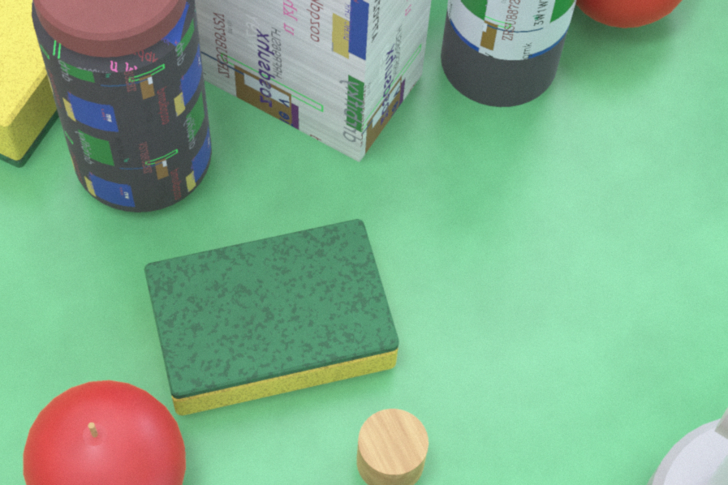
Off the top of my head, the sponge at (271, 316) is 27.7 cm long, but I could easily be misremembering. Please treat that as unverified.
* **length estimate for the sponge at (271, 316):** 10.2 cm.
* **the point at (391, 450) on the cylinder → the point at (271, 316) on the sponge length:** 8.1 cm.
